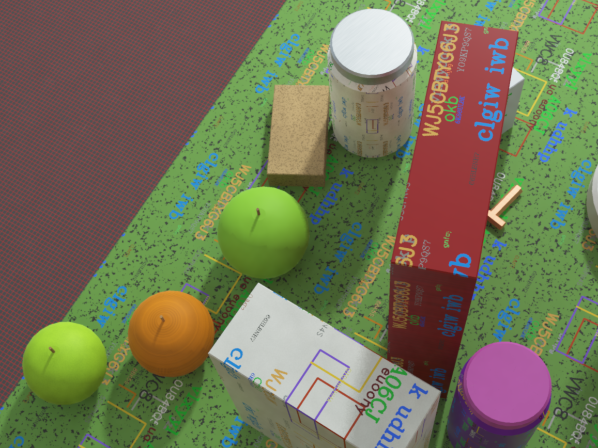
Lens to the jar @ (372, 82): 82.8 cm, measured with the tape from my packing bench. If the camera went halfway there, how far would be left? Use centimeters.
41.4 cm
